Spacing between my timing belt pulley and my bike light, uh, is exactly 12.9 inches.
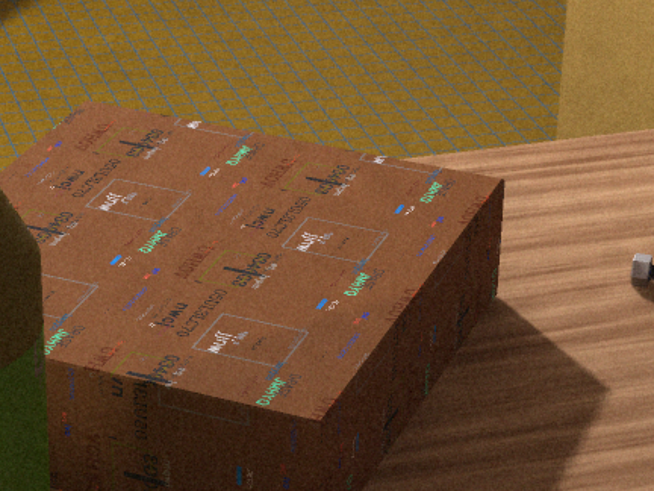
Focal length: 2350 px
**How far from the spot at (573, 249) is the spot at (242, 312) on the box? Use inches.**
6.7 inches

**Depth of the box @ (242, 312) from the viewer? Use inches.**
26.1 inches

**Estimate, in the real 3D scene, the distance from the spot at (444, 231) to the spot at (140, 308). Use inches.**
4 inches

